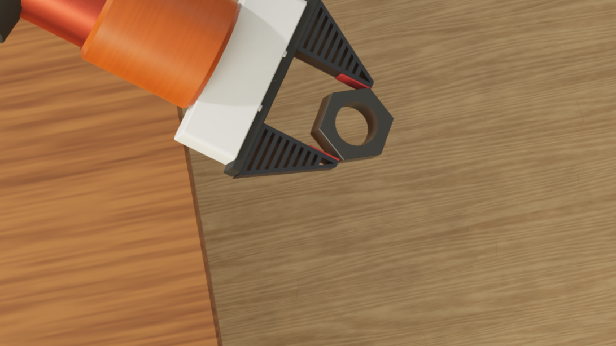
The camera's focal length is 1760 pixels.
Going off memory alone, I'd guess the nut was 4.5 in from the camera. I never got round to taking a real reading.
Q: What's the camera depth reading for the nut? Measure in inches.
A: ~39.3 in
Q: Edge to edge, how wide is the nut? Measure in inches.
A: ~1.6 in
